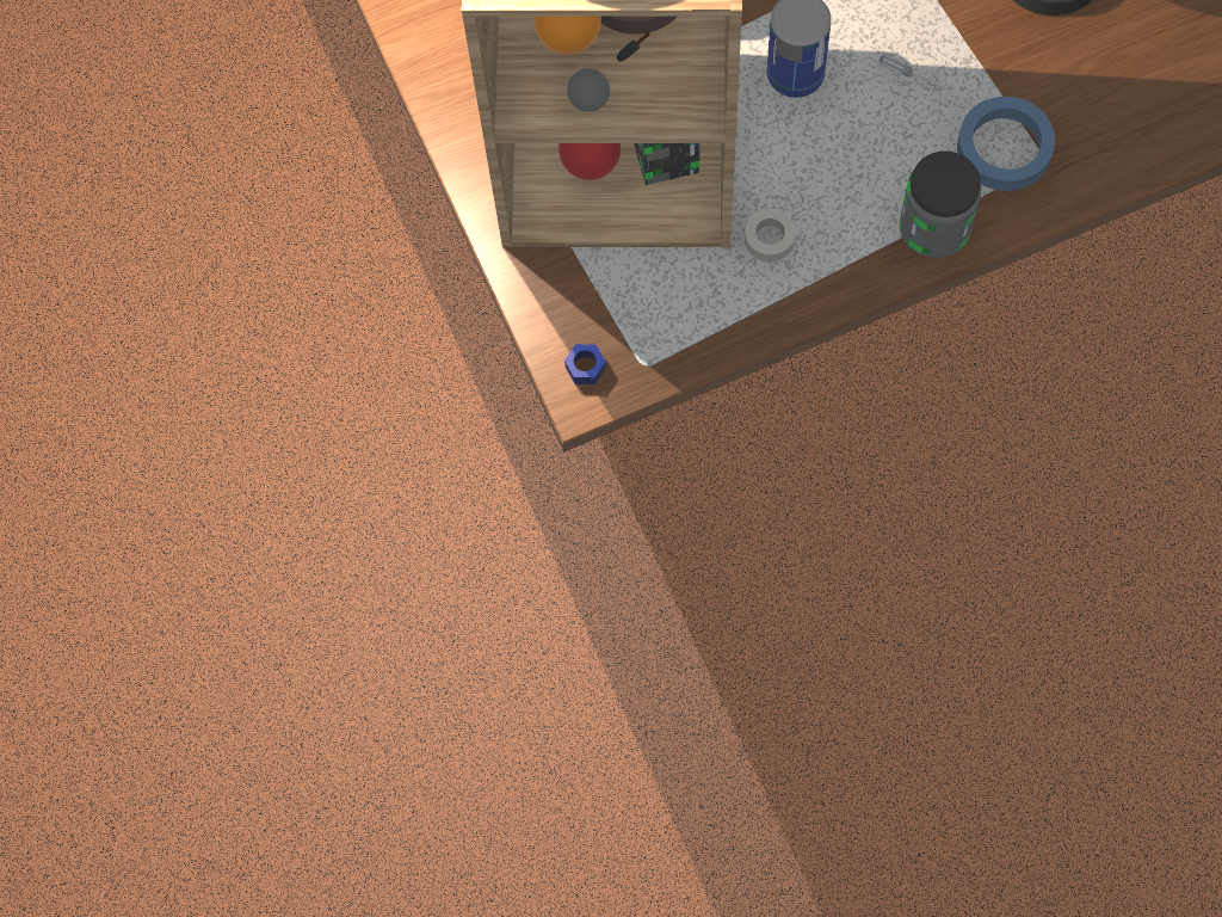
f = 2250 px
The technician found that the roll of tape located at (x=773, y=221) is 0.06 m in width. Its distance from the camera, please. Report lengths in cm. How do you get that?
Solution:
True size = 6.0 cm (given)
Endpoints: (745, 235), (795, 235)
Apparent size = 795 - 745 = 50 px
Depth = focal length * true size / apparent size = 2250 * 6.0 / 50 = 270.0 cm
